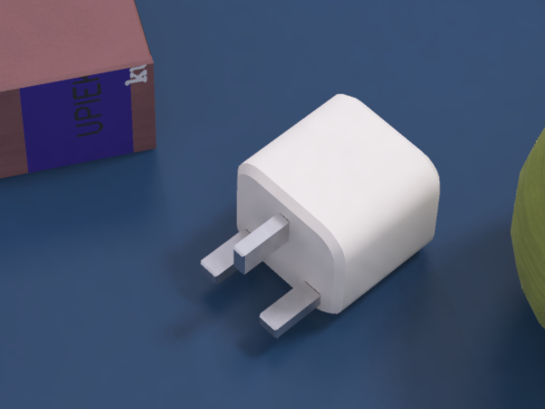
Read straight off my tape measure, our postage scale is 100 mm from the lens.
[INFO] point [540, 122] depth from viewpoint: 620 mm
